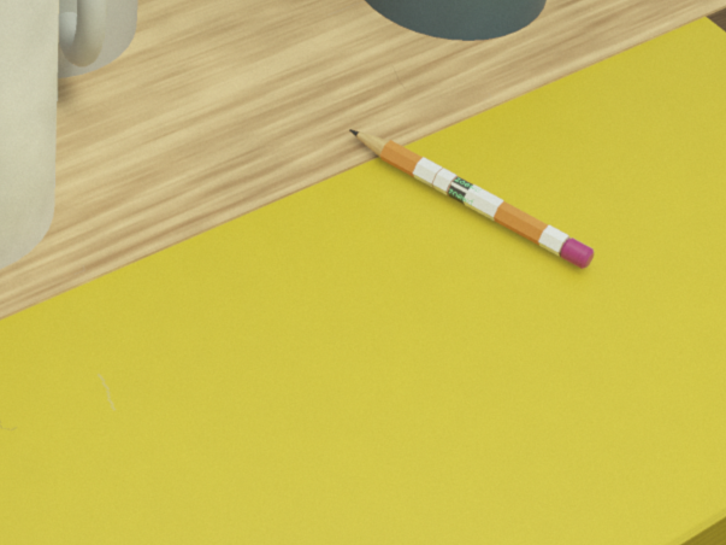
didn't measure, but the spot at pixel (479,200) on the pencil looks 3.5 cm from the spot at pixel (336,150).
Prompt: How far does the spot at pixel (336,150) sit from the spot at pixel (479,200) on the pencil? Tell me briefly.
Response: 5.7 cm

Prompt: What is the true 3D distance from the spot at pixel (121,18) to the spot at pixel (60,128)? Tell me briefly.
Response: They're about 5 cm apart.

